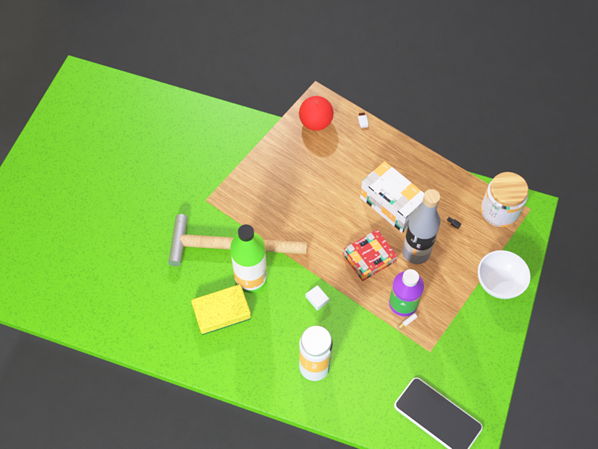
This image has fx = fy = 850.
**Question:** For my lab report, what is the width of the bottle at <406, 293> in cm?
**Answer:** Roughly 6 cm.

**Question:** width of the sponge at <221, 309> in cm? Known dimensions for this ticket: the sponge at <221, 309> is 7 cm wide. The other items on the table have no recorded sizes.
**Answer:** According to the information above, 7 cm.

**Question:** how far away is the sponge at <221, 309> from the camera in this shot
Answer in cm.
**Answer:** 162 cm from the camera.

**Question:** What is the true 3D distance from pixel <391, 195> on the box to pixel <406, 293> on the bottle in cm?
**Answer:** 22 cm

